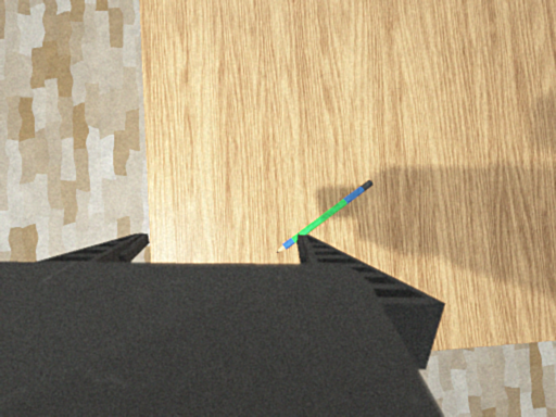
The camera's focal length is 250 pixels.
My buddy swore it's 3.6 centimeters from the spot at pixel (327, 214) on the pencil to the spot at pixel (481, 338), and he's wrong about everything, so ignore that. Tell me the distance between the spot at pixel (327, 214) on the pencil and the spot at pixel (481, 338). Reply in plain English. The Euclidean distance from the spot at pixel (327, 214) on the pencil to the spot at pixel (481, 338) measures 24.9 centimeters.
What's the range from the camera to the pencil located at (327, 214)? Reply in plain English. The z-distance from the camera to the pencil located at (327, 214) is 30.7 centimeters.
